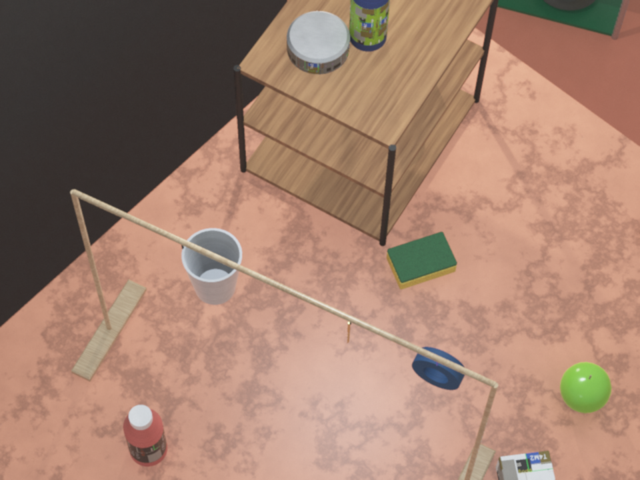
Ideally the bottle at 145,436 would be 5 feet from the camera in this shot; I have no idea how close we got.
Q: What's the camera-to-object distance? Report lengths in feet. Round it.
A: Around 7 feet.
